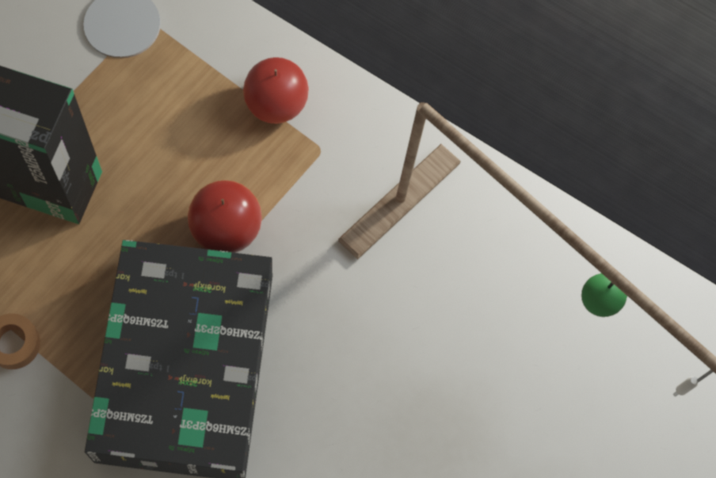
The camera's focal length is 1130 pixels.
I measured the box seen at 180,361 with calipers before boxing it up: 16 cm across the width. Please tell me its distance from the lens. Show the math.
Physical size = 16.0 cm (from the question)
Edges: (103, 349), (259, 370)
Size in pixels = √((259 − 103)² + (370 − 349)²) = 157 px
Distance from the camera = focal length × physical size / size in pixels = 1130 × 16.0 / 157 = 115.2 cm
